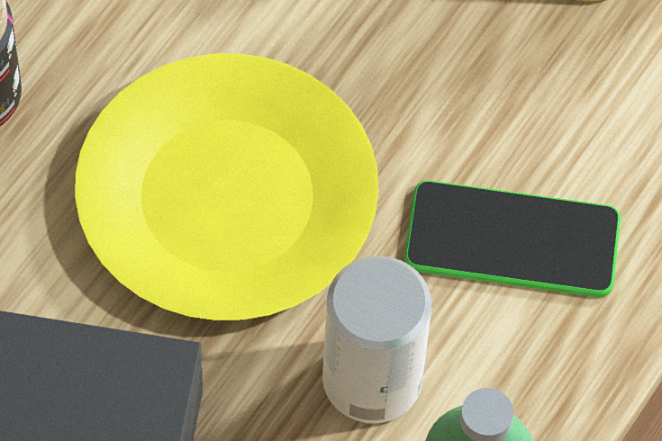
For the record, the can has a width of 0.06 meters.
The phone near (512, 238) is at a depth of 1.82 meters.
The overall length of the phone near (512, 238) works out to 0.13 meters.
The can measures 0.06 meters across.
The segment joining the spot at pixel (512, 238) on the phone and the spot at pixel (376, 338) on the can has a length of 0.19 meters.
